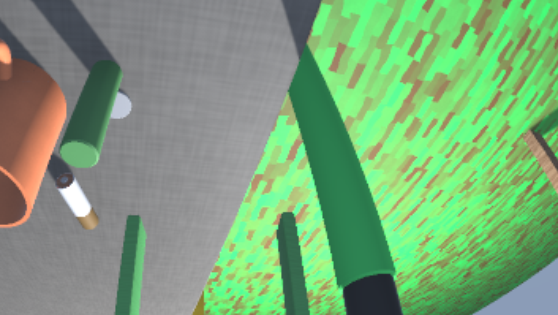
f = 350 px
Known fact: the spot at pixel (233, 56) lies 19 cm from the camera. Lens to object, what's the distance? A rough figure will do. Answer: 19 cm
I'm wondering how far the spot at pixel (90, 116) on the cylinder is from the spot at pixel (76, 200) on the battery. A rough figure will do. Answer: 13 cm
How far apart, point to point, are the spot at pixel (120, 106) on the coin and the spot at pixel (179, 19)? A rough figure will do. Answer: 7 cm
